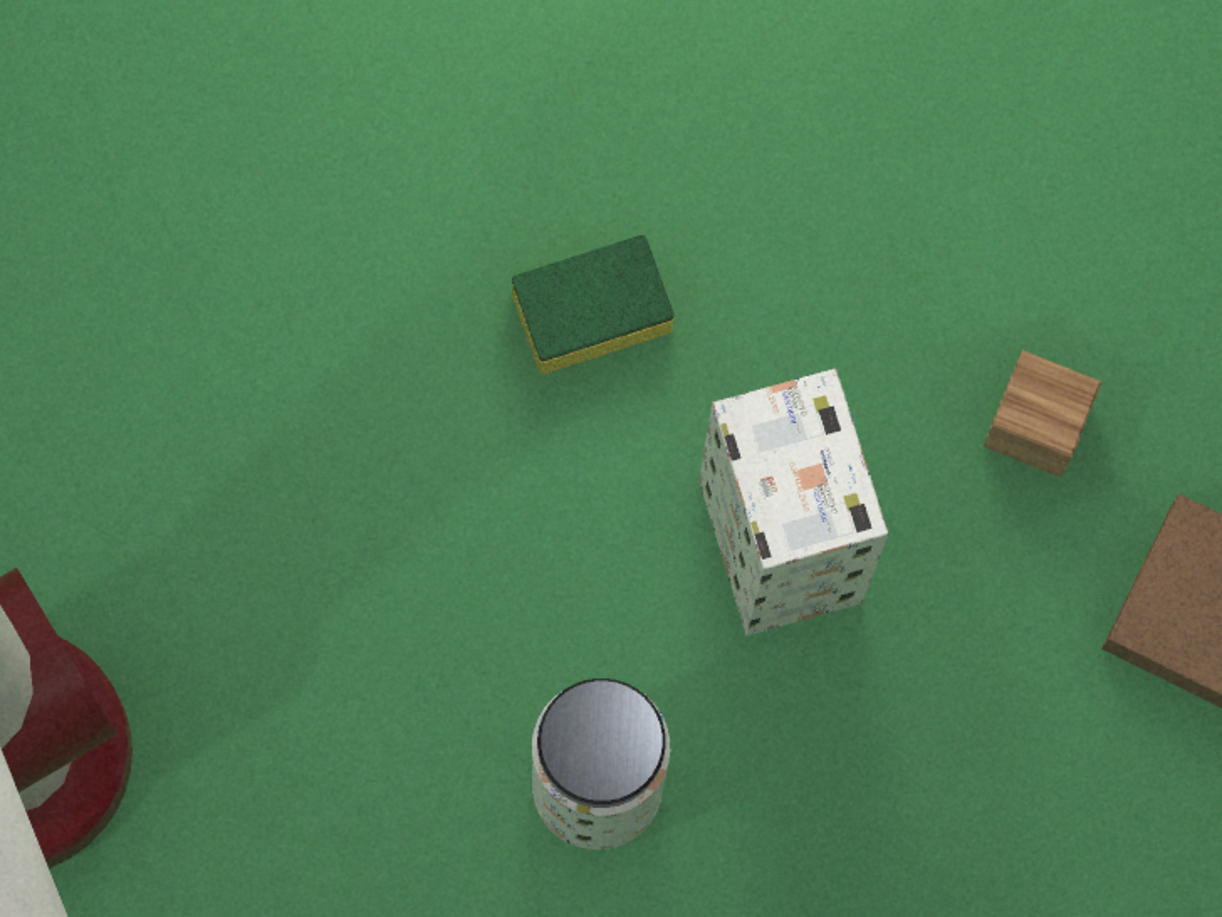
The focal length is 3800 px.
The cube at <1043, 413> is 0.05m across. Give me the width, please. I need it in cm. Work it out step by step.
Real size ≈ 5.0 cm (as stated)
Answer: 5.0 cm
